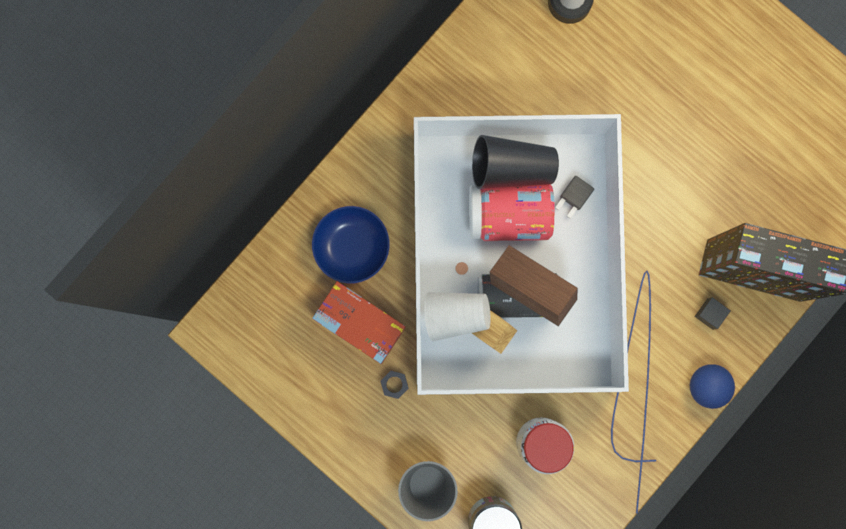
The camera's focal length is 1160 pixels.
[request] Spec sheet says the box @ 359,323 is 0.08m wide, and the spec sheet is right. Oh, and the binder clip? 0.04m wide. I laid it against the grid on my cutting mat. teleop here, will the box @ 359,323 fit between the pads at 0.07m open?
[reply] no
